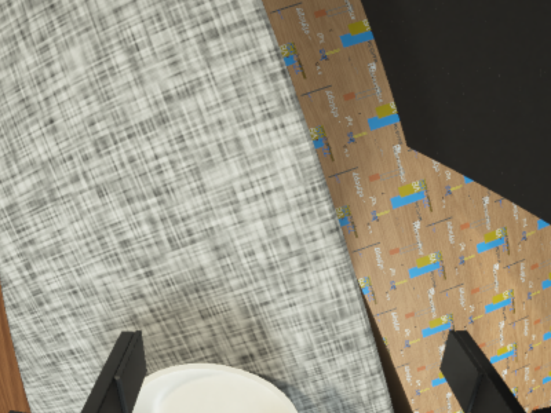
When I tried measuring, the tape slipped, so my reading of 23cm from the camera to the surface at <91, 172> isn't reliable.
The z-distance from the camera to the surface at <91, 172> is 17cm.
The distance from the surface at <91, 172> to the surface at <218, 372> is 10cm.
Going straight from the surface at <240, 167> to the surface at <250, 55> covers 4cm.
